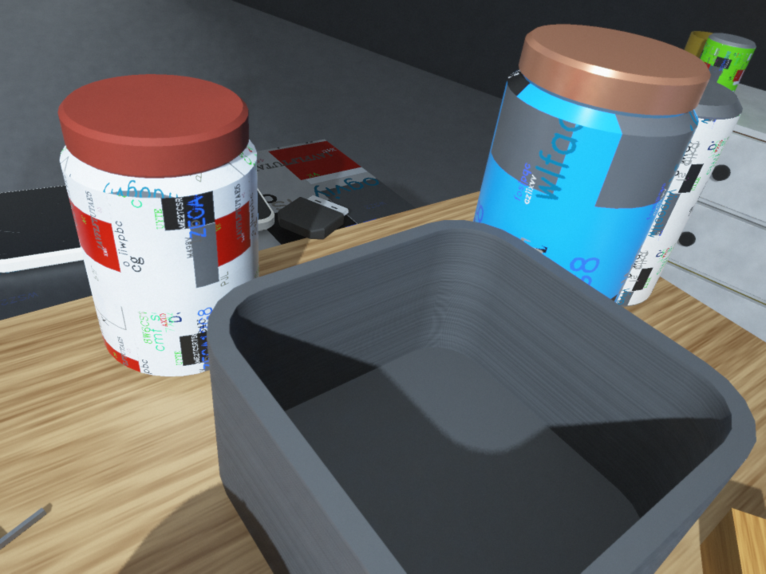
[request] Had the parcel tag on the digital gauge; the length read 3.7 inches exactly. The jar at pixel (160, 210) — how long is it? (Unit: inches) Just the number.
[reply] 5
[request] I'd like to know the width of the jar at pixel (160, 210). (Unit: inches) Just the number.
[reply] 2.6
